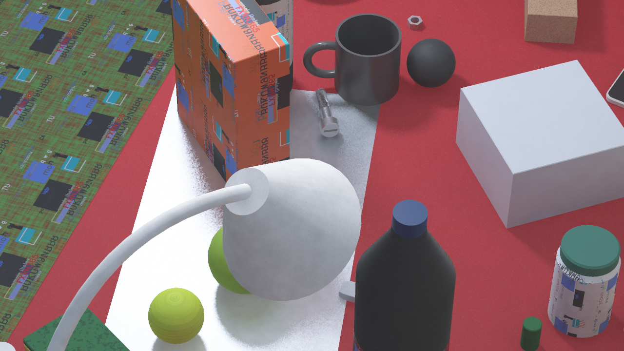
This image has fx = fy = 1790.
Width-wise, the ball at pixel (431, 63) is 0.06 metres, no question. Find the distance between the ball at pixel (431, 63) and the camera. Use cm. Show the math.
Physical size ≈ 6.0 cm, as given
Endpoints: (406, 63), (455, 63)
Size in pixels = 455 - 406 = 49 px
Depth = focal length × physical size / size in pixels = 1790 × 6.0 / 49 = 219.2 cm
